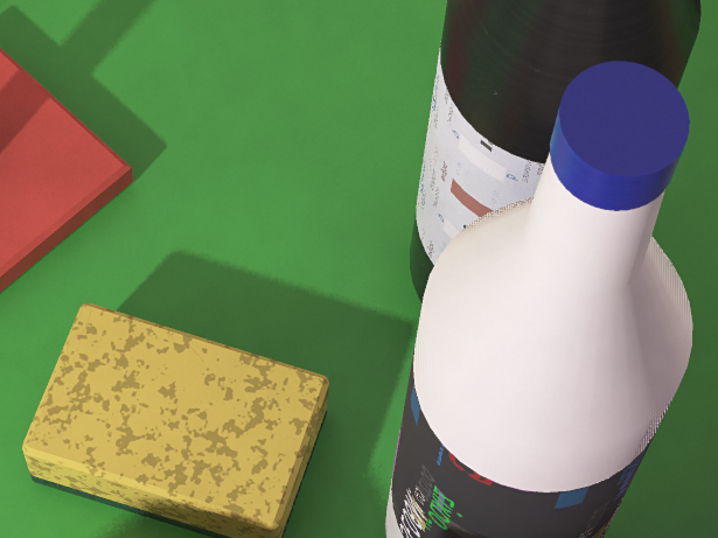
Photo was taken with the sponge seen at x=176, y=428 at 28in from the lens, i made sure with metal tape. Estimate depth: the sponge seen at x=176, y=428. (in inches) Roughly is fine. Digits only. 28
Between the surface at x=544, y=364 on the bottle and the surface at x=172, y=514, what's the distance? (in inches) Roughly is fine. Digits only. 9
